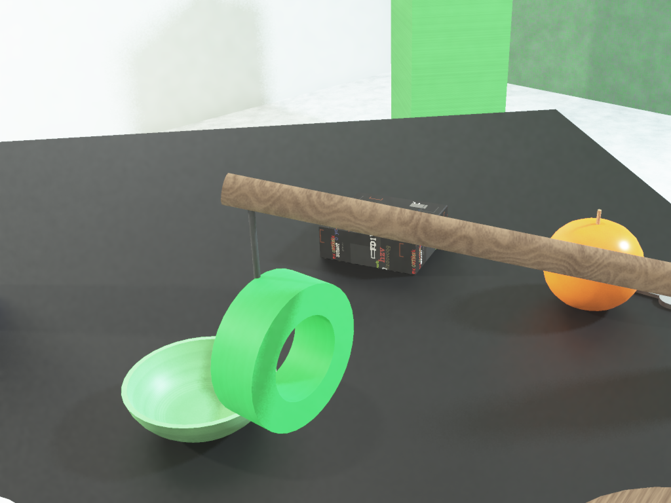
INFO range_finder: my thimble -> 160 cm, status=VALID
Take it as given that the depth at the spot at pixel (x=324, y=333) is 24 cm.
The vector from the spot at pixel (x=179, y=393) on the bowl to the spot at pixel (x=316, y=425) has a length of 7 cm.
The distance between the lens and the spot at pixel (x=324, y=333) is 24 cm.
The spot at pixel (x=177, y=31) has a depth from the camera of 255 cm.
